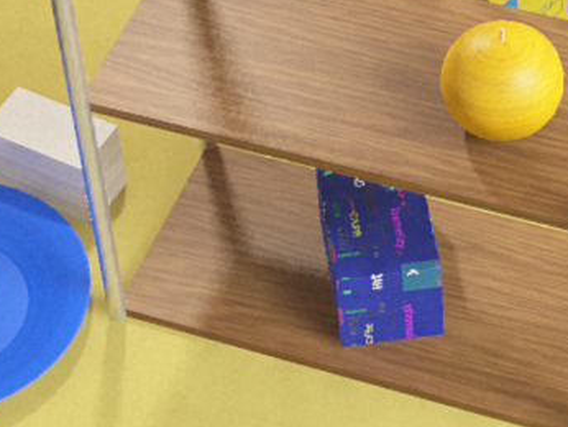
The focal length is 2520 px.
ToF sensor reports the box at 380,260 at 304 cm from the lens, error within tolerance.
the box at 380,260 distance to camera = 304 cm
